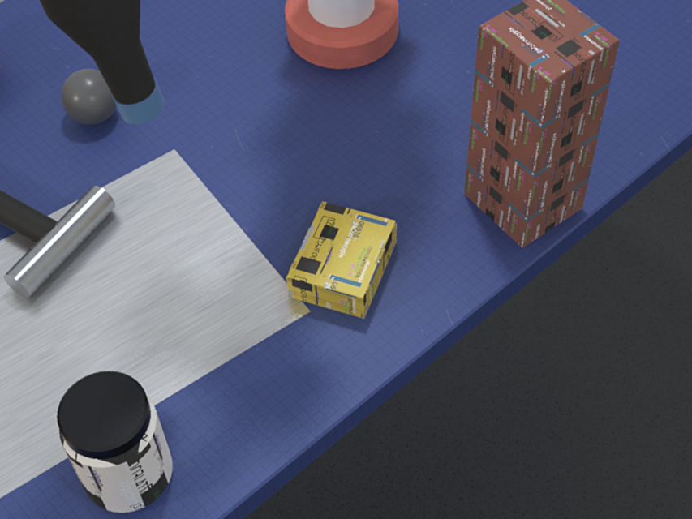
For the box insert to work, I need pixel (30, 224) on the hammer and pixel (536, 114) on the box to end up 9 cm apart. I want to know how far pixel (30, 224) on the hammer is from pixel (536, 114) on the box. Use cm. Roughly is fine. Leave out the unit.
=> 43
